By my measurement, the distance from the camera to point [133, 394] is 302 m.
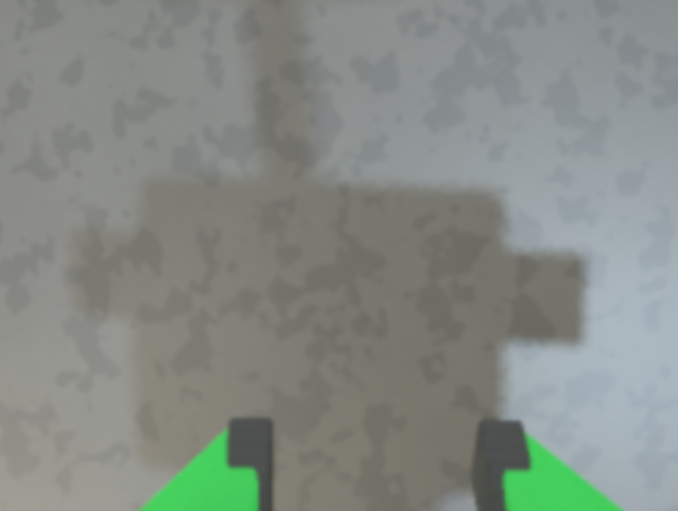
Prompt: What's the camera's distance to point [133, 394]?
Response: I think there's been a mix-up: it looks like 302 millimeters, not 302 m.

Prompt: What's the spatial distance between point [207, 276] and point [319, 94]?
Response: 62 millimeters.

